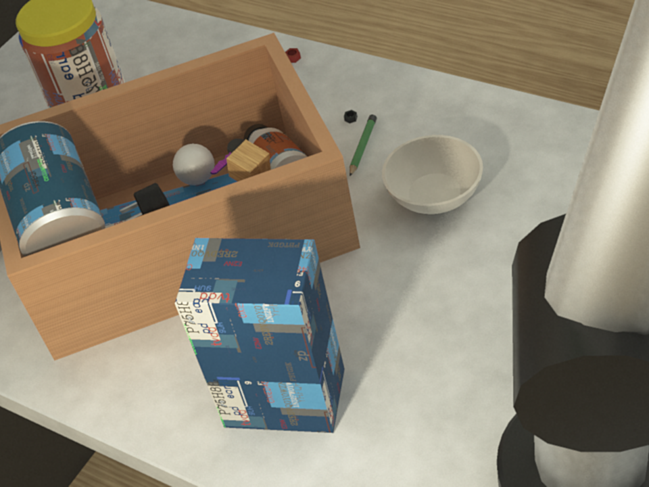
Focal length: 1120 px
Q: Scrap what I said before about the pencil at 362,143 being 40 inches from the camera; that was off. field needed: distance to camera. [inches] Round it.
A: It's about 45 inches away.
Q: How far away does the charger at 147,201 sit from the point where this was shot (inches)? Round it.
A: I'd estimate 41 inches.
